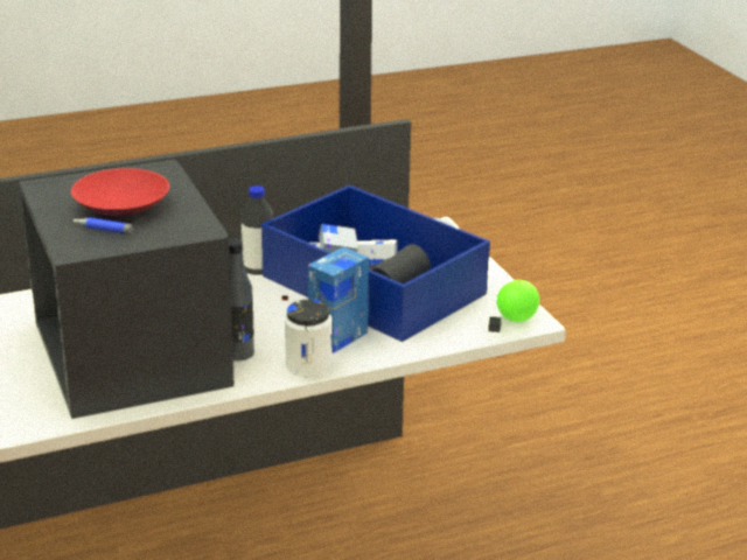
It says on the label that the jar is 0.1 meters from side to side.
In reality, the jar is 0.1 meters wide.
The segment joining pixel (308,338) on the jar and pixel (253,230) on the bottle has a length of 0.51 meters.
